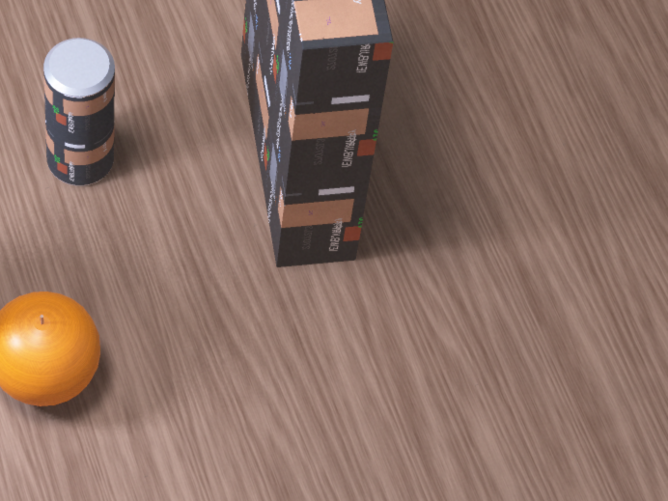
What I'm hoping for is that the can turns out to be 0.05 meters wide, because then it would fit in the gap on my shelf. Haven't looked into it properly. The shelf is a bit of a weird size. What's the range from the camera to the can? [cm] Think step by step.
Physical span ≈ 5.2 cm
Edge pixels: (45, 111), (114, 111)
Span in pixels = 114 − 45 = 69 px
Focal length ≈ 2490 px
Distance from the camera = focal length × physical span / span in pixels = 2490 × 5.2 / 69 = 187.7 cm
